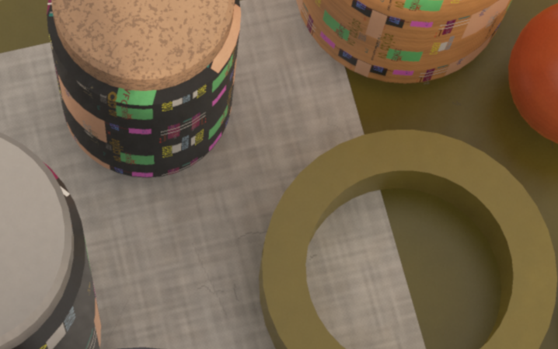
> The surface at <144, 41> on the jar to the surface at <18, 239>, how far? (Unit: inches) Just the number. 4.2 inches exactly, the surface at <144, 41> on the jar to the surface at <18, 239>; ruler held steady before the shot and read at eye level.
4.2
